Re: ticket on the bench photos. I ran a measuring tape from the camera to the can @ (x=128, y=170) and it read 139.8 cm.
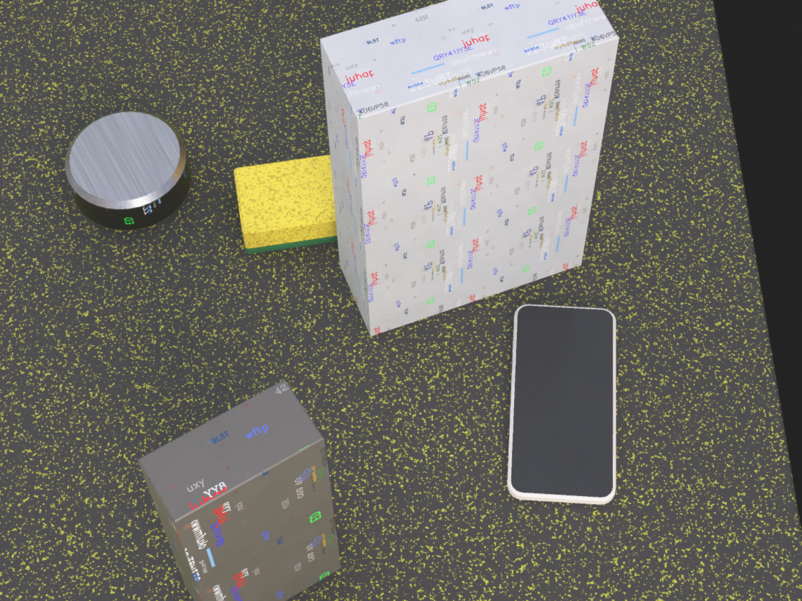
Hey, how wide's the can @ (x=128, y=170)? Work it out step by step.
Depth = 139.8 cm (given)
Edge pixels: (71, 190), (185, 151)
Size in the image = √((185 − 71)² + (190 − 151)²) = 120 px
Focal length ≈ 1530 px
Real size = depth × size in the image ÷ focal length = 139.8 × 120 ÷ 1530 = 11.0 cm
